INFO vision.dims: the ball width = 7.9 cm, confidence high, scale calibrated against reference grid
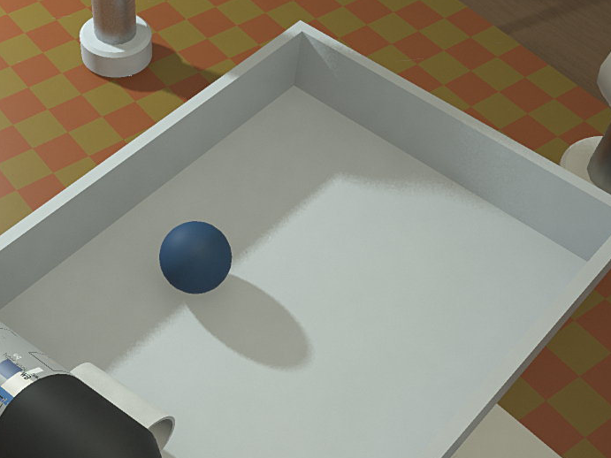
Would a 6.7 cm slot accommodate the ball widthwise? no
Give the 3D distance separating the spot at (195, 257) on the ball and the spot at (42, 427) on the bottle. It comes to 30.5 cm.
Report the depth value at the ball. 91.9 cm.
